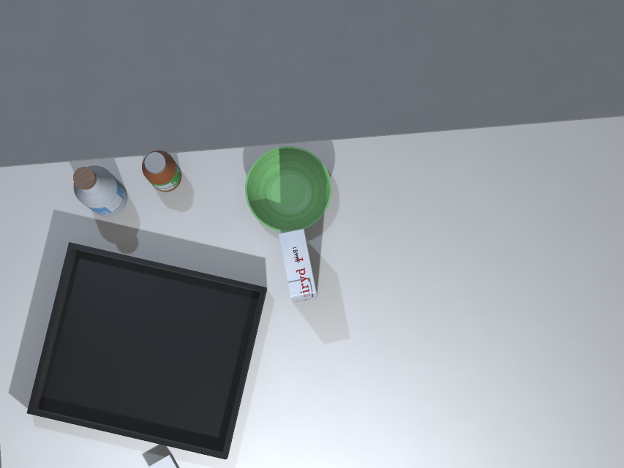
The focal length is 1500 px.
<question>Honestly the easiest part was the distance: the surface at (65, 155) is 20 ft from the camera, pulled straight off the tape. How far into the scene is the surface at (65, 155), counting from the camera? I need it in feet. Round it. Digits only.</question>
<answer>20</answer>
